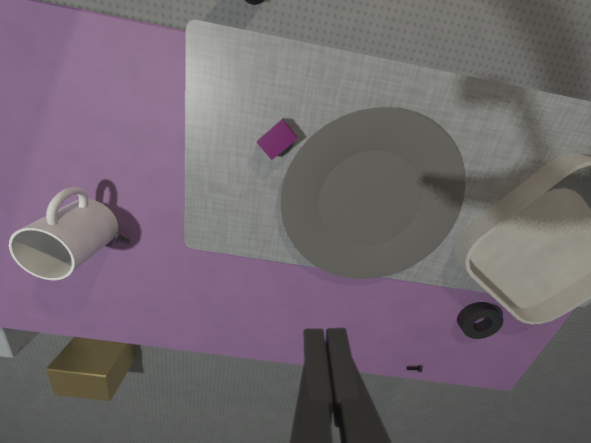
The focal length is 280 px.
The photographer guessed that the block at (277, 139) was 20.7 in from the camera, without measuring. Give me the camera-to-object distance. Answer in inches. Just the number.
13.4
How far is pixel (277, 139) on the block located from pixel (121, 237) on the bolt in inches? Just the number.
11.2
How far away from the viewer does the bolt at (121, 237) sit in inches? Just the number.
16.8
